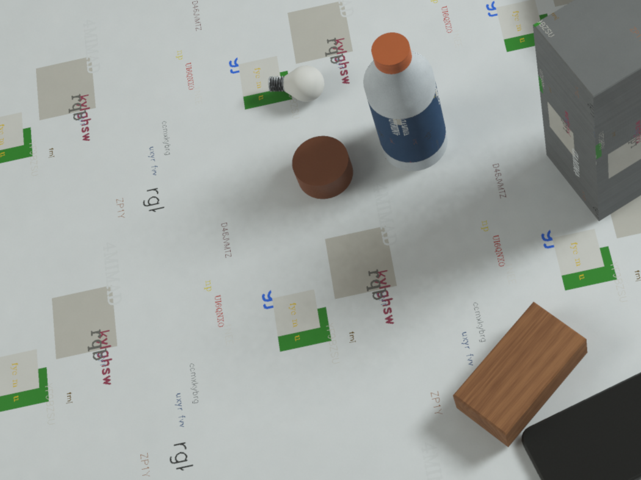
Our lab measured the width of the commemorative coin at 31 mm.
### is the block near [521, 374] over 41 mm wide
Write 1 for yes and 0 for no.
1

